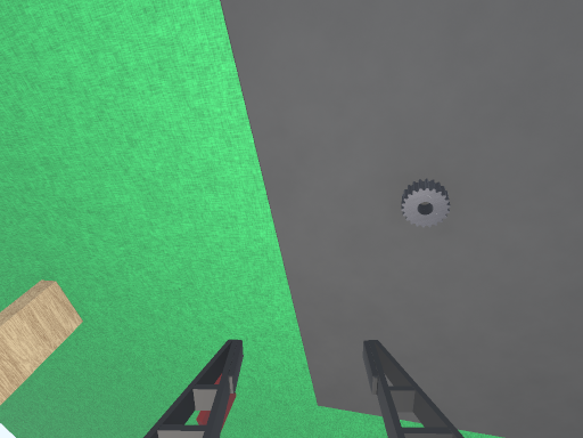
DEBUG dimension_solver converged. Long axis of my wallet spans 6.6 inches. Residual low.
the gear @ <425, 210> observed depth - 13.3 inches
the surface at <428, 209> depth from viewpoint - 13.2 inches
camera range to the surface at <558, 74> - 10.3 inches
